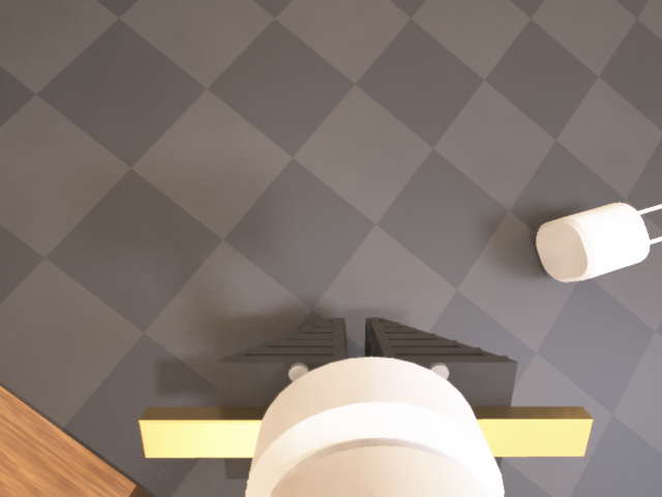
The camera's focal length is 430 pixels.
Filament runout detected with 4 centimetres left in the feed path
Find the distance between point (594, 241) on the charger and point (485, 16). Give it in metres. about 0.119 meters
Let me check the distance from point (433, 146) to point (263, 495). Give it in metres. about 0.152 meters
